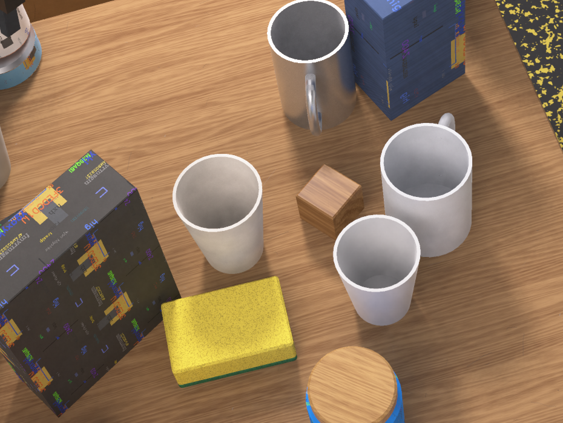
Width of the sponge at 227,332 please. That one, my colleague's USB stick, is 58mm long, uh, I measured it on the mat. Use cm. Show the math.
Depth ≈ 119.3 cm
Endpoints: (217, 289), (237, 374)
Span in pixels = √((237 - 217)² + (374 - 289)²) = 87 px
Focal length ≈ 1310 px
Physical span = depth · span in pixels / focal length = 119.3 · 87 / 1310 = 7.9 cm
